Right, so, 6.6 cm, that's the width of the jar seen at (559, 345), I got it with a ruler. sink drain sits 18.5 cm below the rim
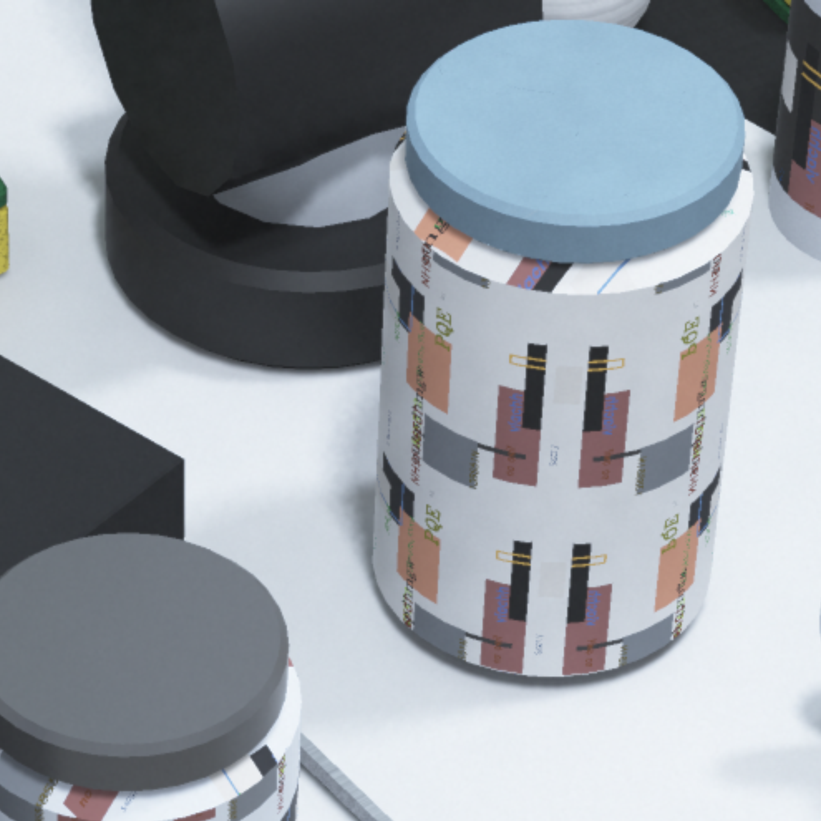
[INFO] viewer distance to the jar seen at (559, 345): 84.5 cm
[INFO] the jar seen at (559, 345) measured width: 6.6 cm
